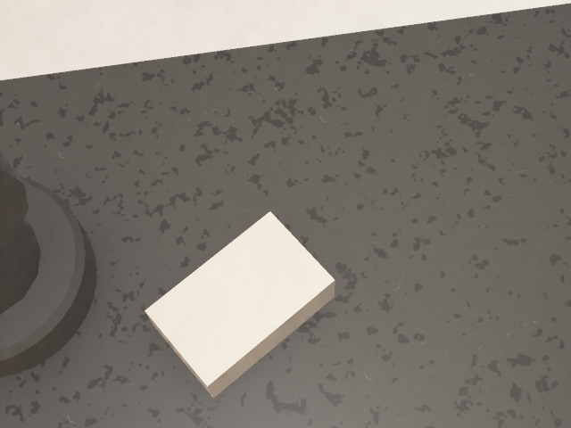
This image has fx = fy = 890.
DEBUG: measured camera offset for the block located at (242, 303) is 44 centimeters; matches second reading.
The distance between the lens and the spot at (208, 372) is 42.7 centimeters.
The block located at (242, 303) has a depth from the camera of 44 centimeters.
